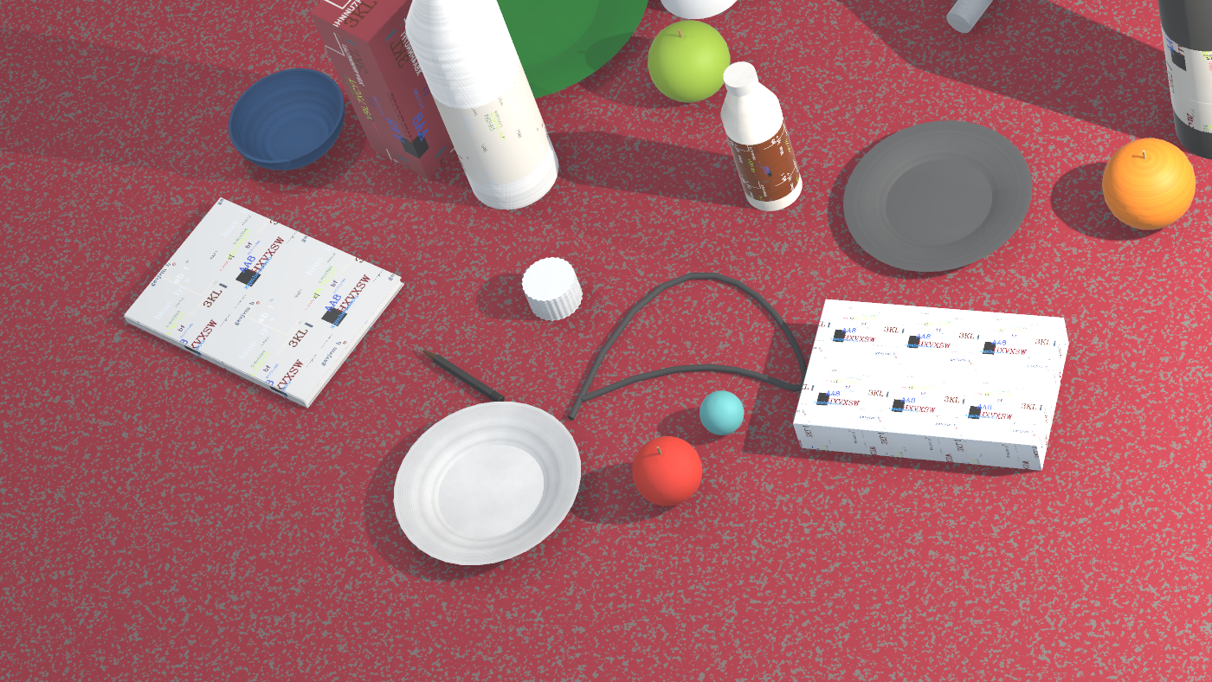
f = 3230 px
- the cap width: 0.05 m
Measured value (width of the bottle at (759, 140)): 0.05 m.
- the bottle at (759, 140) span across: 0.05 m
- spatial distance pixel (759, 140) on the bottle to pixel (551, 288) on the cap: 0.22 m
